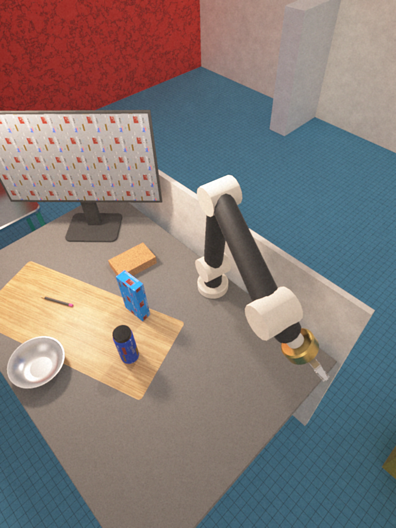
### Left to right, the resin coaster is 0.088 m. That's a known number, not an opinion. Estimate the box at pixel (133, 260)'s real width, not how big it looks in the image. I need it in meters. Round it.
0.1 m

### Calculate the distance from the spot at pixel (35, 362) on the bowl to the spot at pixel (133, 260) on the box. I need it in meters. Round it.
0.5 m

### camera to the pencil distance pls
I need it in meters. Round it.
1.4 m

